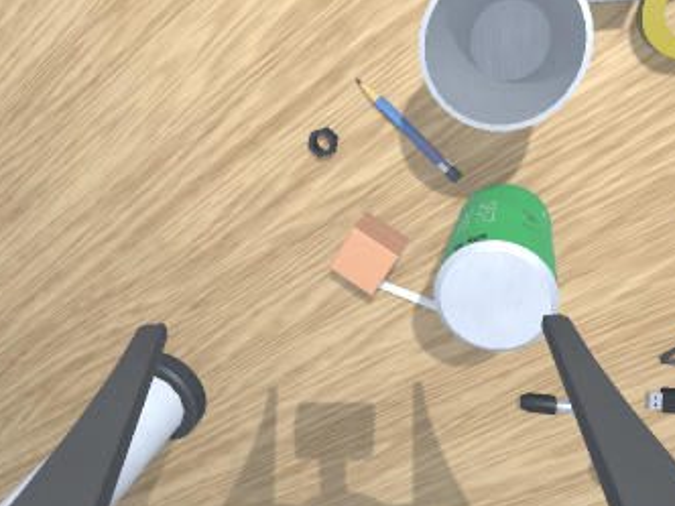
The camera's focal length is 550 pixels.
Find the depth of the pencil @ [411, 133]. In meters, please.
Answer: 0.38m.
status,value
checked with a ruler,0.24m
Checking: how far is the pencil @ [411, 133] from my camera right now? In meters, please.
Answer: 0.24m.
